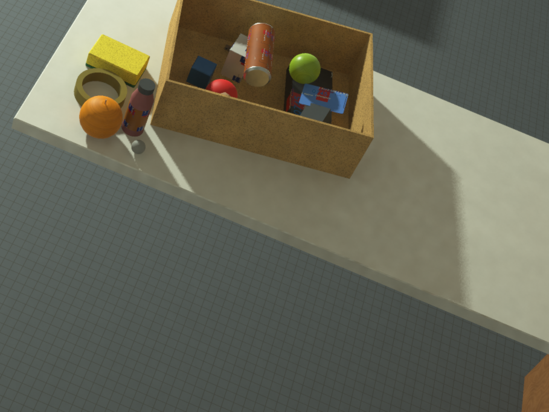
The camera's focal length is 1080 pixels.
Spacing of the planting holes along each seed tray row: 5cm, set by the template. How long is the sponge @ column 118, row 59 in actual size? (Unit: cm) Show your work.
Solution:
Distance ~ 207.8 cm
Endpoints: (91, 48), (143, 72)
Size in pixels = sqrt((143 - 91)**2 + (72 - 48)**2) = 57 px
Actual size = distance * size in pixels / focal length = 207.8 * 57 / 1080 = 11.0 cm
